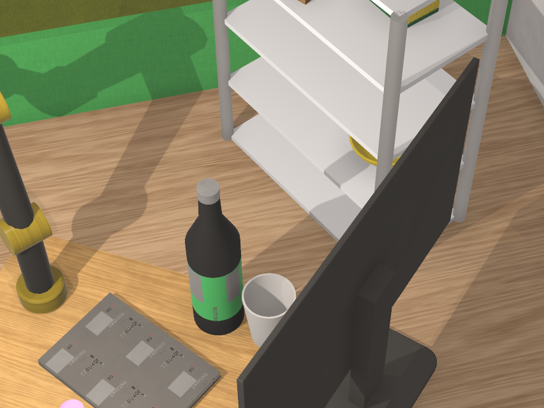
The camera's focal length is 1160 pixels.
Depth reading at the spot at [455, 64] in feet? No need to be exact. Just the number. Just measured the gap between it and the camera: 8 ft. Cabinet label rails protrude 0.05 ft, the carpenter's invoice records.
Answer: 8
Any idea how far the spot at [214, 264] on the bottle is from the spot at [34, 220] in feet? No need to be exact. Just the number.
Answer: 1
